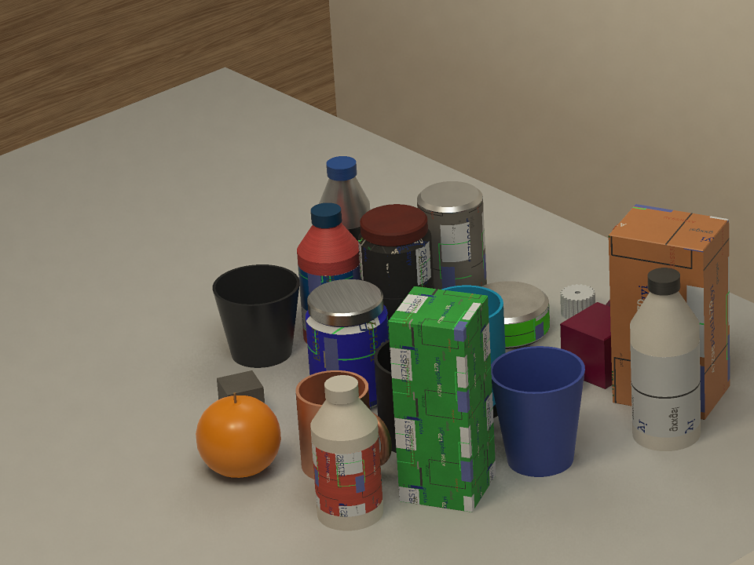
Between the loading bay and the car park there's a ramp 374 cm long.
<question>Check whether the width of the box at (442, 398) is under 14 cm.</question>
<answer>yes</answer>
